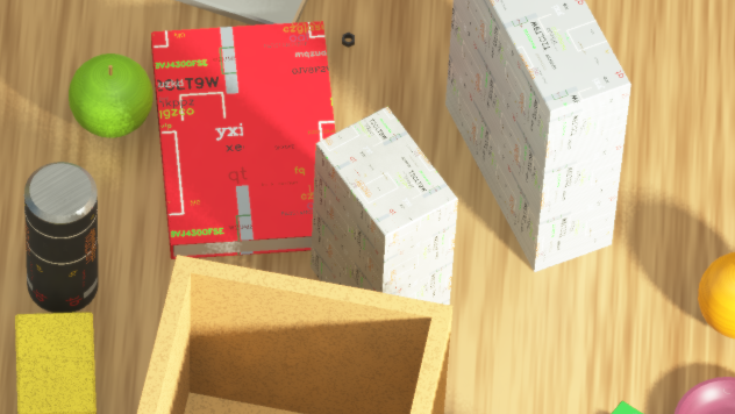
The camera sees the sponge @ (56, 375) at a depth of 4.42 meters.
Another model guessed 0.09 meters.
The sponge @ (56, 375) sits 4.42 meters from the camera.
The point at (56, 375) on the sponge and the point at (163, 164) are 0.21 meters apart.
